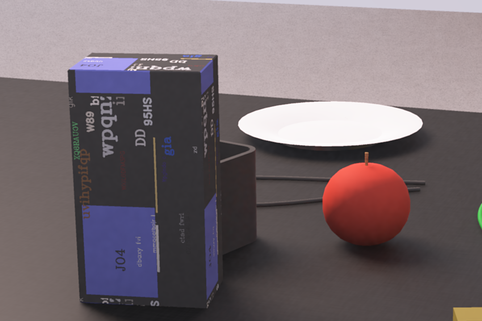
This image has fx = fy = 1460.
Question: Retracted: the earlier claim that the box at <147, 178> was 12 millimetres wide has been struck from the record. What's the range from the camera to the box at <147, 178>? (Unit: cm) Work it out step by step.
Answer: True size ≈ 10.6 cm
Opposite edges: (73, 182), (220, 179)
Apparent size = √((220 - 73)² + (182 - 179)²) = 147 px
Depth = focal length × true size / apparent size = 1460 × 10.6 / 147 = 105.3 cm
